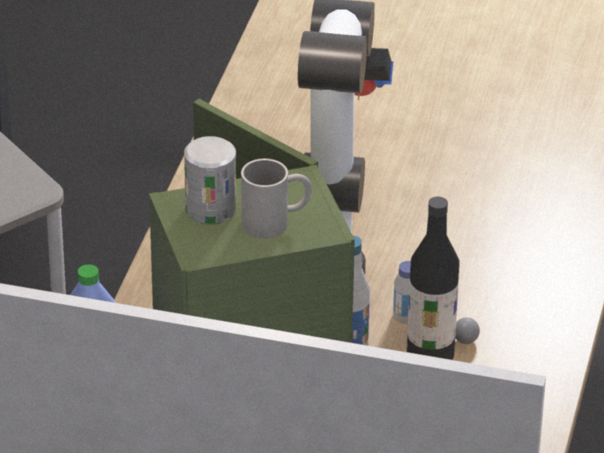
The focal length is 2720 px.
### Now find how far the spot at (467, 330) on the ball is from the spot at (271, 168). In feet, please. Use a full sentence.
The direct distance between the spot at (467, 330) on the ball and the spot at (271, 168) works out to 1.8 feet.

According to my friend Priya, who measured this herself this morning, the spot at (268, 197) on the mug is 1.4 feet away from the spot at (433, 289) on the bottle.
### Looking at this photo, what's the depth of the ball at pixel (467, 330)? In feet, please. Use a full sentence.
The scene depth at the ball at pixel (467, 330) is 14.3 feet.

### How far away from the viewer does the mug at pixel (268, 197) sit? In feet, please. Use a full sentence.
The mug at pixel (268, 197) has a depth from the camera of 12.9 feet.

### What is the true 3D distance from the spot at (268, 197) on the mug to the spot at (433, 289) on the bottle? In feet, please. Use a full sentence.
Measured point to point, the spot at (268, 197) on the mug and the spot at (433, 289) on the bottle are 1.4 feet apart.

